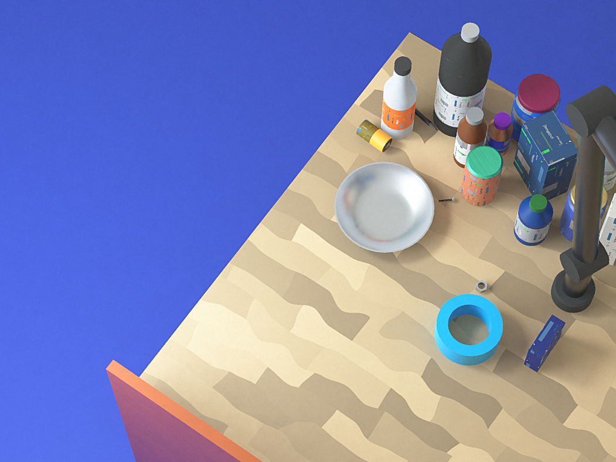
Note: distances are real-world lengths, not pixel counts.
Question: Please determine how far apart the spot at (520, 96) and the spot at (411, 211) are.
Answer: 0.29 m

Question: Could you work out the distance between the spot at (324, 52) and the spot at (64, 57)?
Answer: That's roughly 0.65 m.

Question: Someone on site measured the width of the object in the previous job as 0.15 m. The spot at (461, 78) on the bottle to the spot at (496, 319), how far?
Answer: I get 0.42 m.

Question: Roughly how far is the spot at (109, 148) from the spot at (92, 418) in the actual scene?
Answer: Looks like 0.69 m.

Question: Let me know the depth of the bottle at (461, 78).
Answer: 2.97 m or so.

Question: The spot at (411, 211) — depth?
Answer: 3.11 m, roughly.

